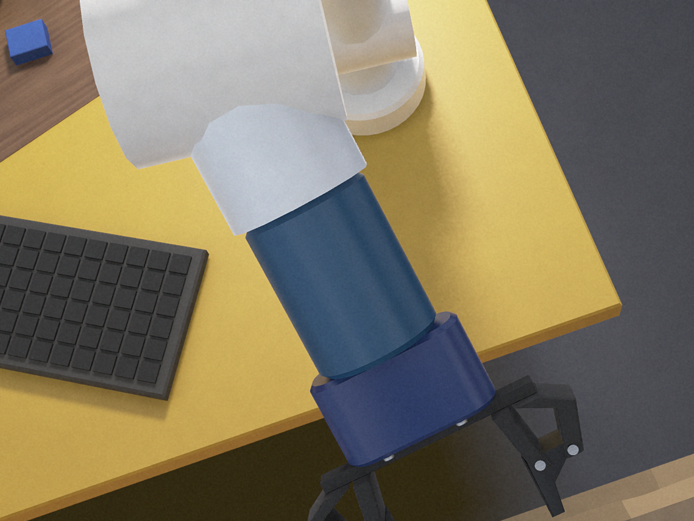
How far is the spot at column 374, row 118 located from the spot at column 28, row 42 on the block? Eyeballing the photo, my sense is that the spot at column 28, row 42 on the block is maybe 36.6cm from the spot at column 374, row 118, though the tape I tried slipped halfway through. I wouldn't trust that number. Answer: About 34cm
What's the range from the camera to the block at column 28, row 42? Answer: About 106cm
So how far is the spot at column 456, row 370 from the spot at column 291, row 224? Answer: About 9cm
